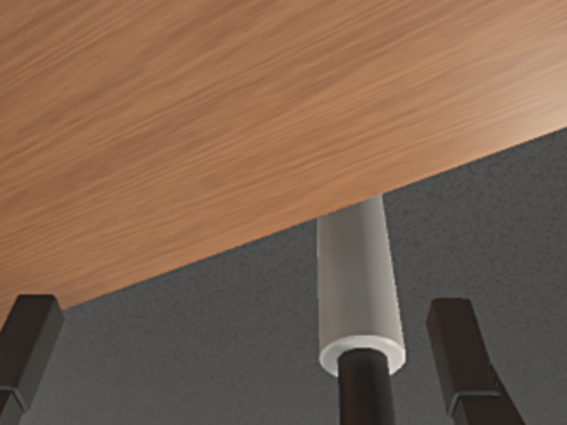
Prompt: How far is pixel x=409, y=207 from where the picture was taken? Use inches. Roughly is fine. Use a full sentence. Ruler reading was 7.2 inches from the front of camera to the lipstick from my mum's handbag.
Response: The camera depth at pixel x=409, y=207 is 52 inches.

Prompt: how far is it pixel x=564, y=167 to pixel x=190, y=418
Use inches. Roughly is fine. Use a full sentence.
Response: A straight line from pixel x=564, y=167 to pixel x=190, y=418 would be 65 inches long.

